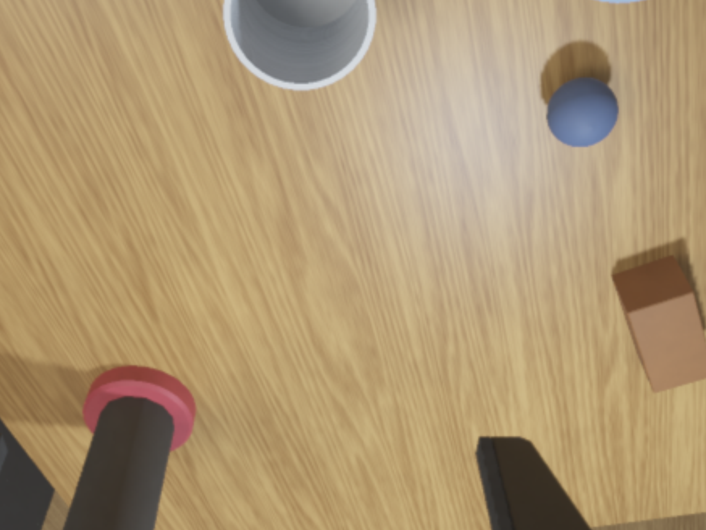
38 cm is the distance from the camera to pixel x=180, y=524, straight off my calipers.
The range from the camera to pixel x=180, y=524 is 38 cm.
